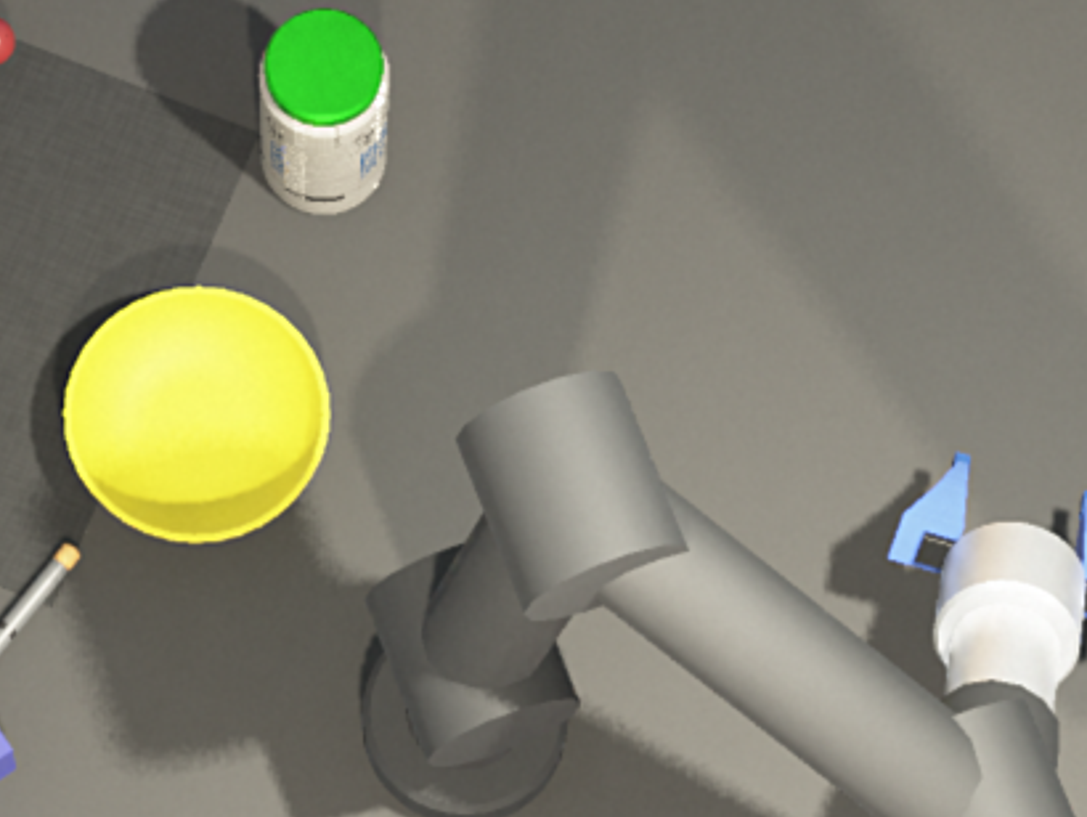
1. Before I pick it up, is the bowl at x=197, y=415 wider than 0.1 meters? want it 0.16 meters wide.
Yes.
